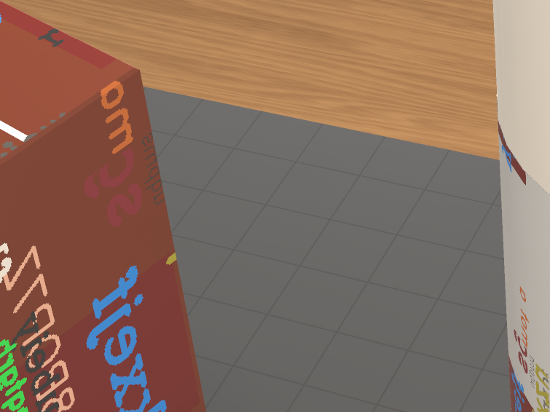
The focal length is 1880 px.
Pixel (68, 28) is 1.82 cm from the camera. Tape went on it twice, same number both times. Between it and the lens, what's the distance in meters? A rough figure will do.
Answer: That 1.82 cm doesn't fit this picture. I'd estimate 1.82 m.
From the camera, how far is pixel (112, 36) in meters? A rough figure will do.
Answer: 1.8 m
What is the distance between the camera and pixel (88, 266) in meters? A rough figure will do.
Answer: 0.43 m
